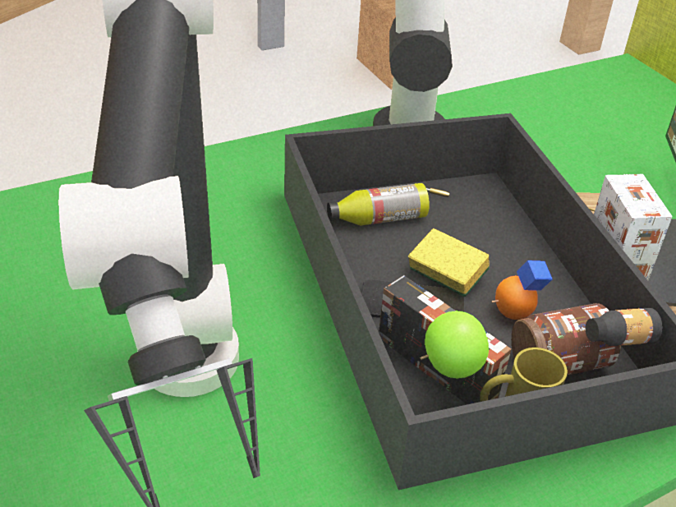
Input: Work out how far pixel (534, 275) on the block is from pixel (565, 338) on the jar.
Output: About 11.3 cm.
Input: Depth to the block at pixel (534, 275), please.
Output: About 117.9 cm.
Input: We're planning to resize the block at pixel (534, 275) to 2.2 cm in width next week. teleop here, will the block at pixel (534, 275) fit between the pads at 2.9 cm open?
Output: No.
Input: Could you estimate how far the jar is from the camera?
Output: About 110.3 cm.
